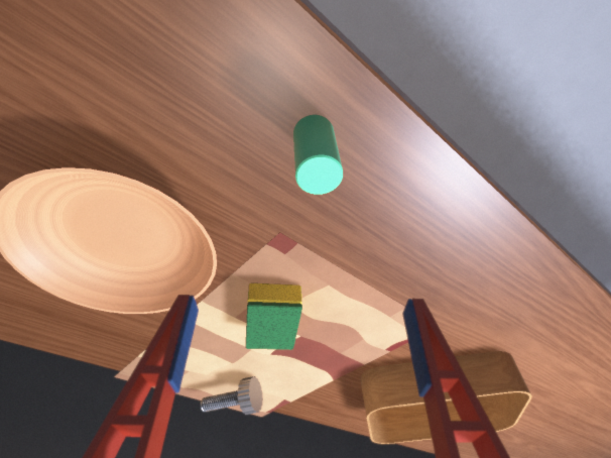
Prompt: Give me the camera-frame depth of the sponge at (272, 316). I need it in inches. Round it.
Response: 15 inches

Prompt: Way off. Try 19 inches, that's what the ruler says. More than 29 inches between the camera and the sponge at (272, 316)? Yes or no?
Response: no

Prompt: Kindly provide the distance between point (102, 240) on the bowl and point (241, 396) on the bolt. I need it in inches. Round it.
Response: 15 inches

